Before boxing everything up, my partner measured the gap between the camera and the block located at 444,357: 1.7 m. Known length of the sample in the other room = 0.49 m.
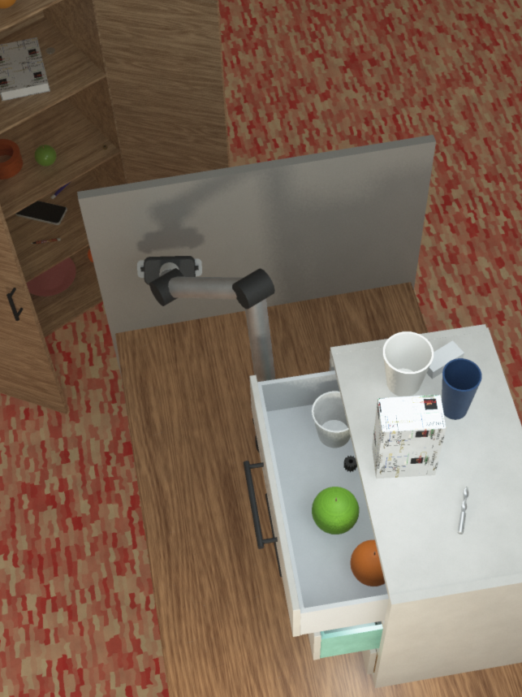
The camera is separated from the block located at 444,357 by 1.7 m.
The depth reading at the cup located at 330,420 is 1.8 m.
